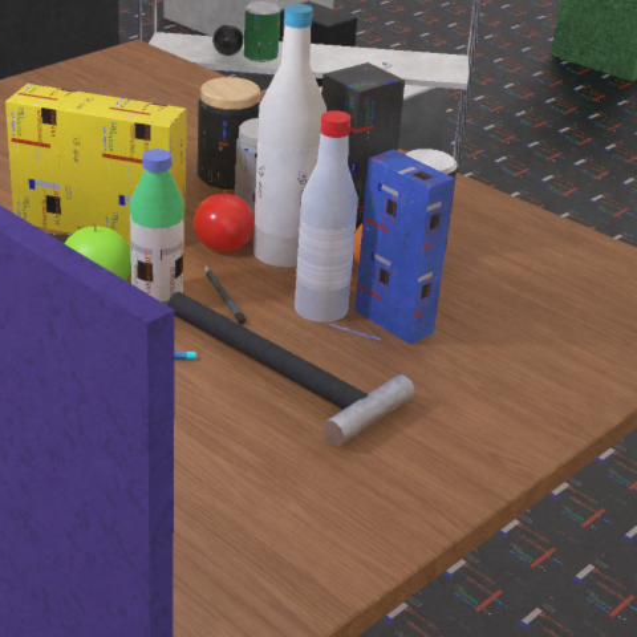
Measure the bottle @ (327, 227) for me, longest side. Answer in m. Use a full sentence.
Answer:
The true length of the bottle @ (327, 227), not its pixel size, is 0.24 m.
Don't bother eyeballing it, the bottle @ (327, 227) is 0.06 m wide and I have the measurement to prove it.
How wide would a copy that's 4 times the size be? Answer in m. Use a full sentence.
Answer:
Going by the figure you gave, it's 0.24 m.
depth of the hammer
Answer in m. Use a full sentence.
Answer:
The distance from the camera to the hammer is 1.32 m.
